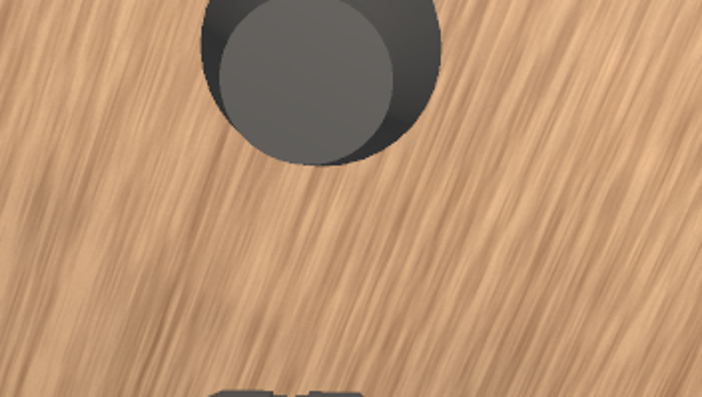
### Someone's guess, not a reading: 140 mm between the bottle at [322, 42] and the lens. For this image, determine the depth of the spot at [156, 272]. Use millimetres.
approximately 346 mm

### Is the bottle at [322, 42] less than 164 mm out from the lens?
no

